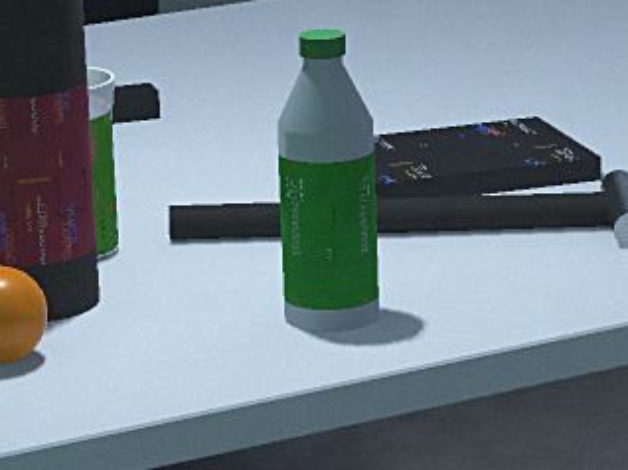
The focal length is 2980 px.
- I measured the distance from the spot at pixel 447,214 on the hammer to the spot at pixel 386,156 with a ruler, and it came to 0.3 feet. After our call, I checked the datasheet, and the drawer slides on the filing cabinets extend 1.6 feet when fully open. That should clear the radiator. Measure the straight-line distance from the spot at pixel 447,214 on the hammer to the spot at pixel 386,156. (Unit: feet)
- 0.3 feet
